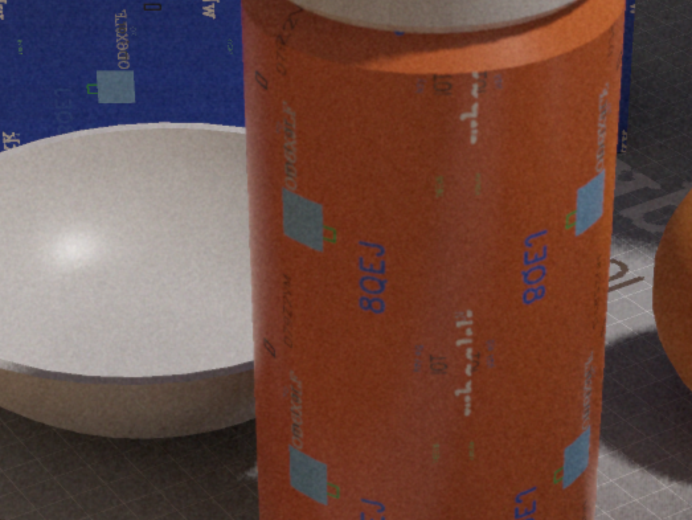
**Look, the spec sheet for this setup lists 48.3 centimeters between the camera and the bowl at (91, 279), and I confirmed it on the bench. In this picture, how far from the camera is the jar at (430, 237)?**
Around 33.7 centimeters.

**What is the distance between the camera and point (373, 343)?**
Around 34.8 centimeters.

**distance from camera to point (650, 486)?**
Around 42.7 centimeters.

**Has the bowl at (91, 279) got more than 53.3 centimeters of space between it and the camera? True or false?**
False.

